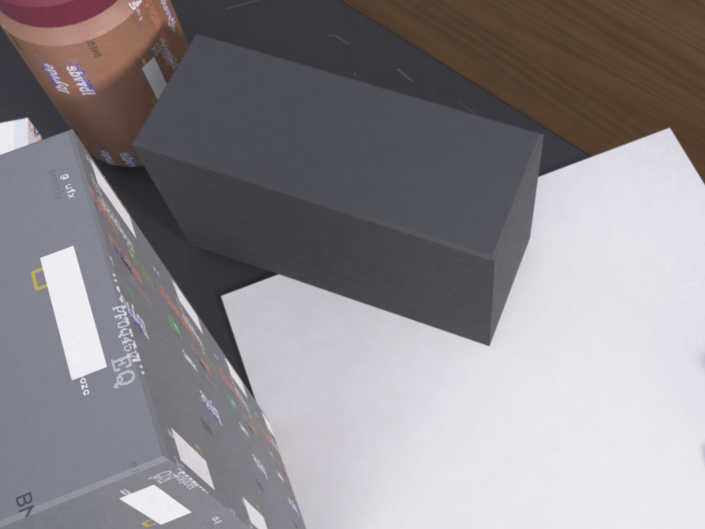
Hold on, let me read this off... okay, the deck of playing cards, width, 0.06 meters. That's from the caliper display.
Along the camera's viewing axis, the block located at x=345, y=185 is 0.32 meters out.
